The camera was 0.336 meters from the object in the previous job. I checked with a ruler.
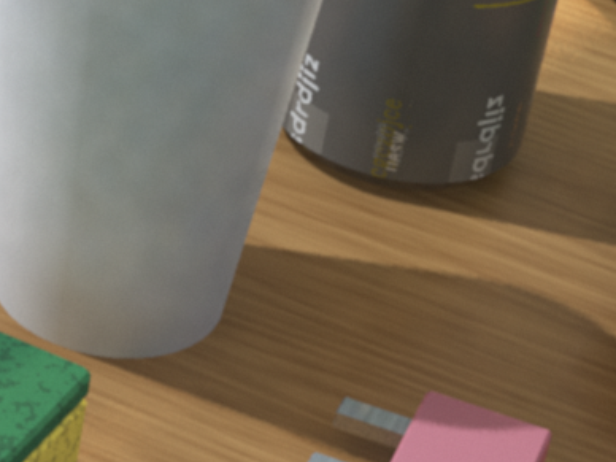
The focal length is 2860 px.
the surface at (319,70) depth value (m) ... 0.7
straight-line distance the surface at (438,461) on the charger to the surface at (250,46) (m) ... 0.095
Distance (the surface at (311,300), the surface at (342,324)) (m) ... 0.011
